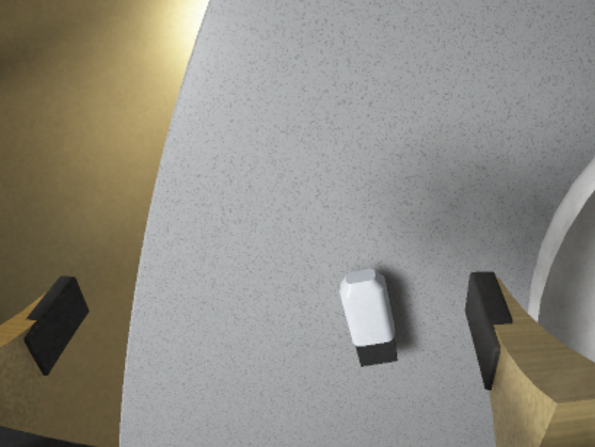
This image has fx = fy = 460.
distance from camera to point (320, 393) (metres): 0.292
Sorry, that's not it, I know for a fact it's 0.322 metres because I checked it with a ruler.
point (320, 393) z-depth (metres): 0.322
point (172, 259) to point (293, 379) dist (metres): 0.121
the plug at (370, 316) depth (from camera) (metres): 0.263
